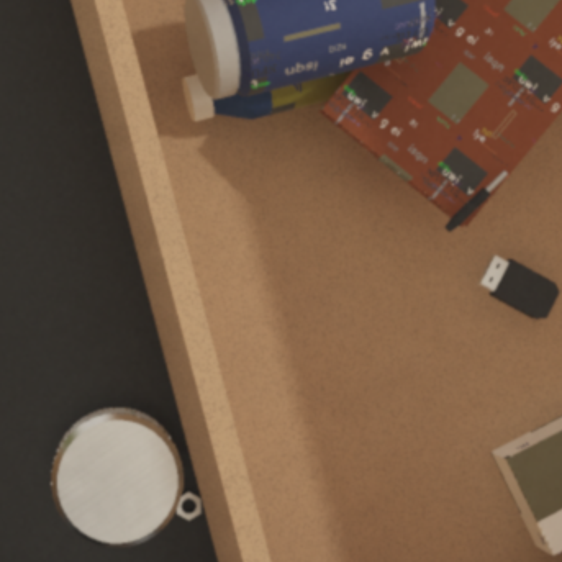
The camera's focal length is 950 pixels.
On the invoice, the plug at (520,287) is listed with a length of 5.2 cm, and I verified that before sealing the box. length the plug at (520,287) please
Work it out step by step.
Real span = 5.2 cm, as given
So the length is 5.2 cm.
